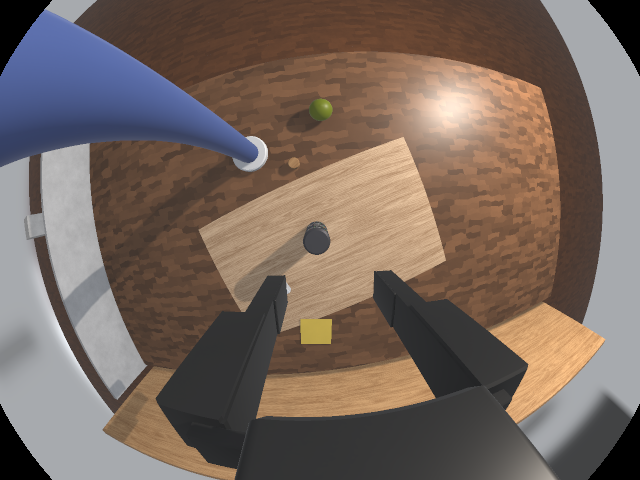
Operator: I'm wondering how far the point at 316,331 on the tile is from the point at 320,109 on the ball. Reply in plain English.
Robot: approx 58.4 centimeters
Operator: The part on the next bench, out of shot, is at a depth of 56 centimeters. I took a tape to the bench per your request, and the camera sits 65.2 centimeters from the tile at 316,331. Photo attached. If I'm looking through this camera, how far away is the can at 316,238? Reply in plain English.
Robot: That's 45.5 centimeters.
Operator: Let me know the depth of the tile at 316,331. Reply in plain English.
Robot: That's 65.2 centimeters.
